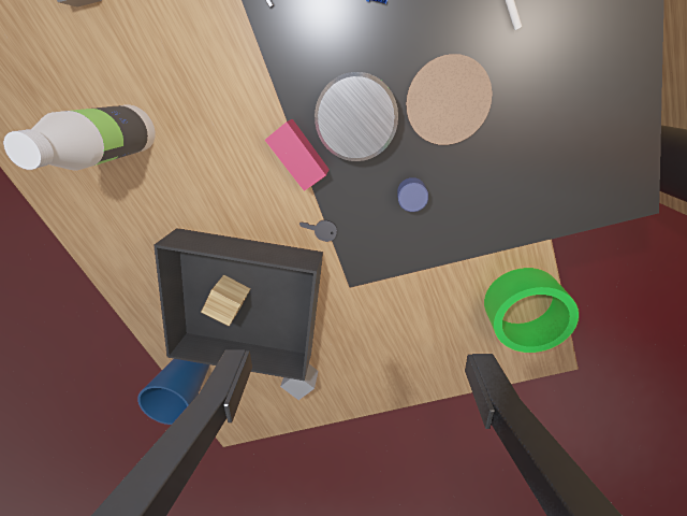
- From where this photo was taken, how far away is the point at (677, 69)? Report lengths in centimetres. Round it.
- 63 centimeters
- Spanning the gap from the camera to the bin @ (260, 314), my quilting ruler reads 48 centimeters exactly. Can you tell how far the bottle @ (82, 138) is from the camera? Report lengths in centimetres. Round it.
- 30 centimeters
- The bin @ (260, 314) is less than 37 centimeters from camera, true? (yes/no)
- no
